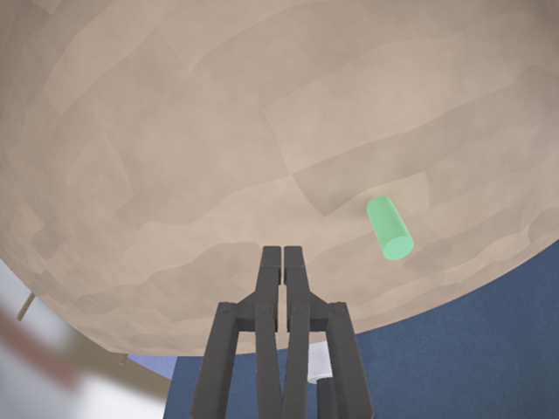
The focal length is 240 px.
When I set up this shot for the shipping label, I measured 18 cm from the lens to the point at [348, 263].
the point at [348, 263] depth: 18 cm
